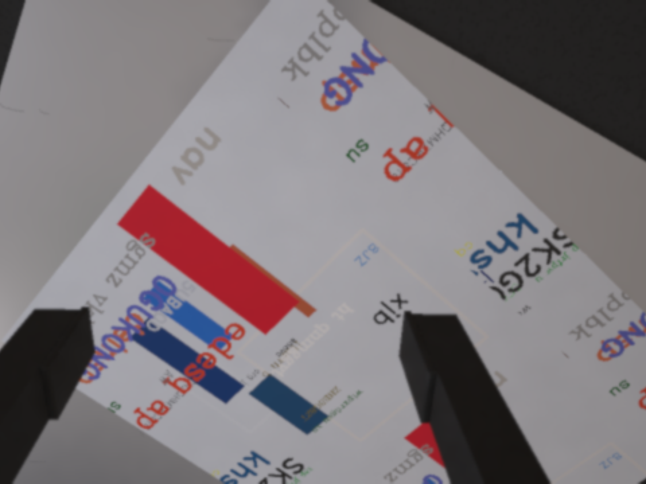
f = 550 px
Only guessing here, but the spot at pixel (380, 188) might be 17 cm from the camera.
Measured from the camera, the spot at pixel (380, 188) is 22.9 cm away.
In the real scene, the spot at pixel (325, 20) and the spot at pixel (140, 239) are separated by 11.8 cm, point to point.
